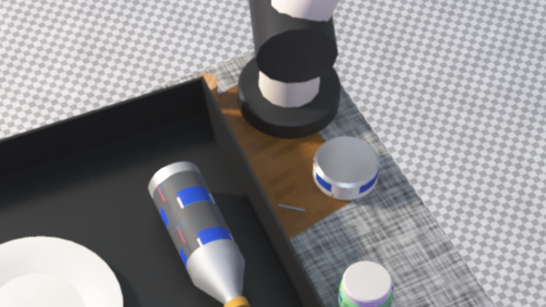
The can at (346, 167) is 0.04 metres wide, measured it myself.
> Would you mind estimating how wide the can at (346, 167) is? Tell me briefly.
0.04 metres wide.
